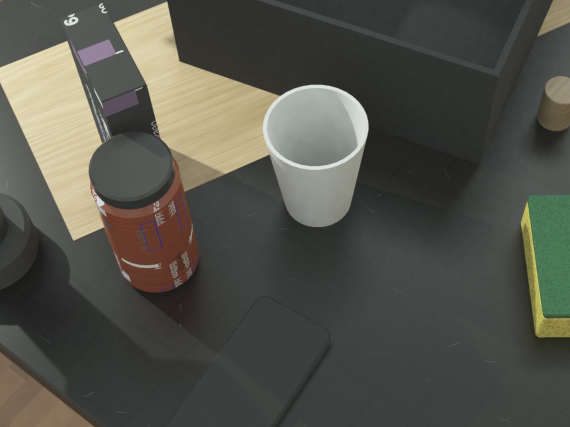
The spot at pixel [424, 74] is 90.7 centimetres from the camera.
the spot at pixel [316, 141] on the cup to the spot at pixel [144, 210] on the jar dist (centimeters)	20.9
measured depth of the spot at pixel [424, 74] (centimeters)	90.7
